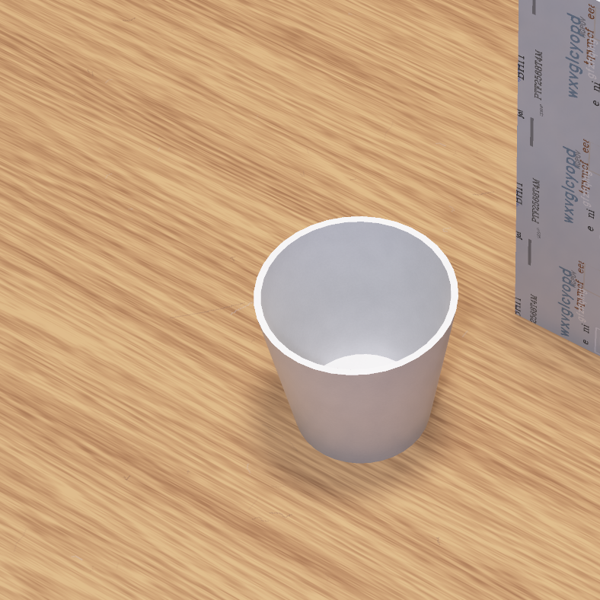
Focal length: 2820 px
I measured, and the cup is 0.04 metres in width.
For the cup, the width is 0.04 metres.
